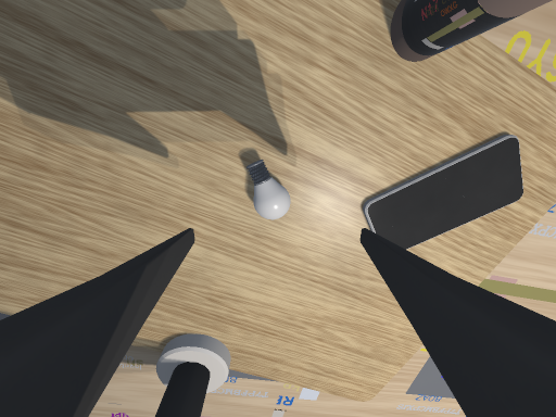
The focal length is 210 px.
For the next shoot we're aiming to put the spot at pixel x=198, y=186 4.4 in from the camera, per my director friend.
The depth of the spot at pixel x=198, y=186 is 7.8 in.
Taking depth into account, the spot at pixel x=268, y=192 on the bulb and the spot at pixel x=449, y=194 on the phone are 7 in apart.
